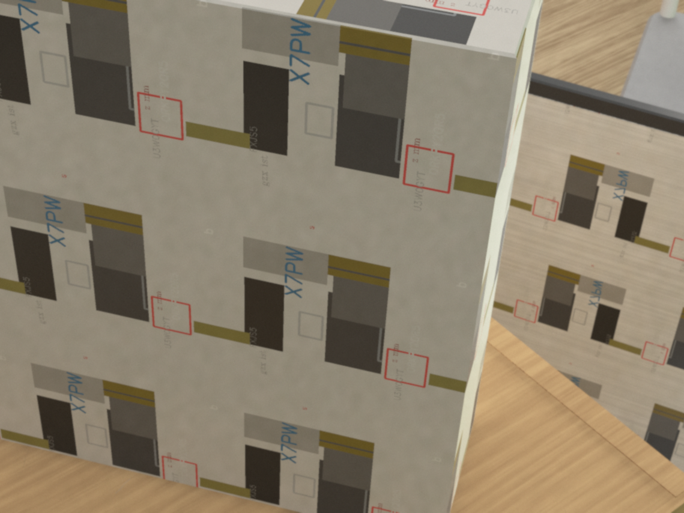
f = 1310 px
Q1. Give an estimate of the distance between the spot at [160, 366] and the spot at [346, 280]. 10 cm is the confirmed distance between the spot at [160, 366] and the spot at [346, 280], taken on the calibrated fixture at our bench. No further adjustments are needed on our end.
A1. 10 cm.

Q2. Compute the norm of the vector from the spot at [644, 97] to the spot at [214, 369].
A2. 215.9 cm.

